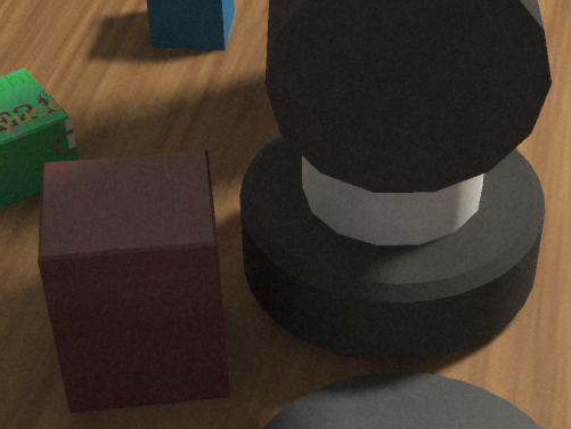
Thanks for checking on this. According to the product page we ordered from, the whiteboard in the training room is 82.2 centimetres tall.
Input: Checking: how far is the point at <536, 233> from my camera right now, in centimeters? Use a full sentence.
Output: Measured from the camera, the point at <536, 233> is 41.9 centimetres away.
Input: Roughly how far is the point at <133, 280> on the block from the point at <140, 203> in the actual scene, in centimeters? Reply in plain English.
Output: Straight-line distance, the point at <133, 280> on the block to the point at <140, 203>: 2.3 centimetres.
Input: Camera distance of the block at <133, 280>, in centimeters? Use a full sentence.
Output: Along the camera's viewing axis, the block at <133, 280> is 37.2 centimetres out.
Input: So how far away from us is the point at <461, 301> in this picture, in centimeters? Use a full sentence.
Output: Along the camera's viewing axis, the point at <461, 301> is 40.3 centimetres out.
